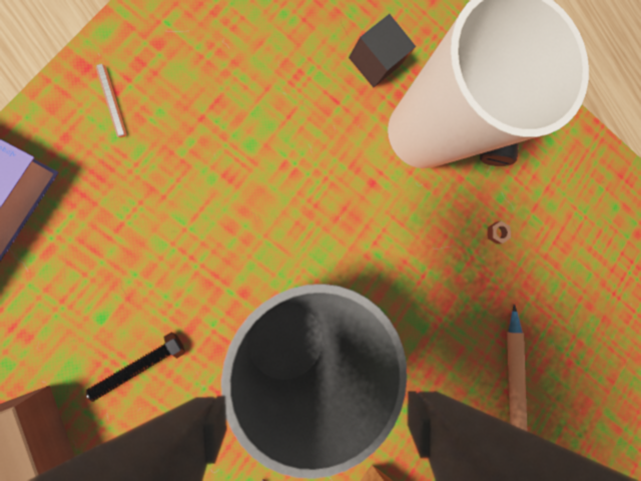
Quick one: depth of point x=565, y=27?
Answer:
19.5 centimeters from the camera.
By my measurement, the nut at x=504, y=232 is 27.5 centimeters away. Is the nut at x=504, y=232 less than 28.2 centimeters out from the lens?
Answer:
yep
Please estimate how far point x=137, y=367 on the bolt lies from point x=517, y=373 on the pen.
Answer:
21.8 centimeters
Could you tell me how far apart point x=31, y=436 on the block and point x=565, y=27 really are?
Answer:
It comes to 29.1 centimeters.
